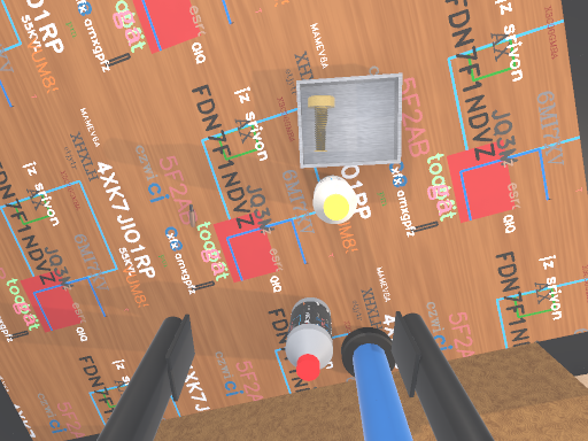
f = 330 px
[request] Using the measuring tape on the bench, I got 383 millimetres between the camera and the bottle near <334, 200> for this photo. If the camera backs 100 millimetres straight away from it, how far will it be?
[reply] 483 millimetres
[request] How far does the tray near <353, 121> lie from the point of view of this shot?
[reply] 479 millimetres
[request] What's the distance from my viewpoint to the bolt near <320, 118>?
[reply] 456 millimetres
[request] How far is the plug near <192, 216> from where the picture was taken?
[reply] 524 millimetres
